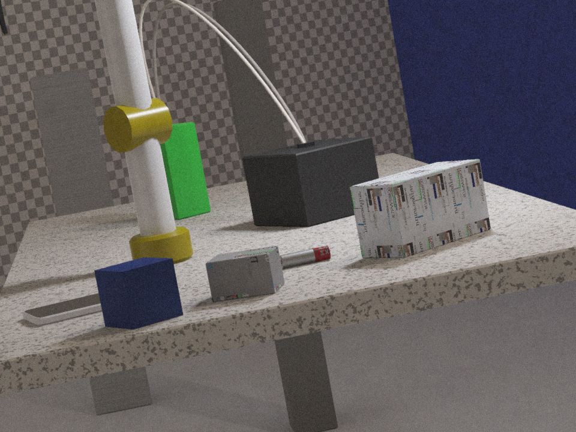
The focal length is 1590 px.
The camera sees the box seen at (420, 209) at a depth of 1.55 meters.
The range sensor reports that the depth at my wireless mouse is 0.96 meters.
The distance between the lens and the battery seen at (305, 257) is 1.6 meters.
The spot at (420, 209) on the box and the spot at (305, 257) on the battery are 0.13 meters apart.
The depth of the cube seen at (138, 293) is 1.41 meters.
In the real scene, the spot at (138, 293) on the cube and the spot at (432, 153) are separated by 4.85 meters, point to point.
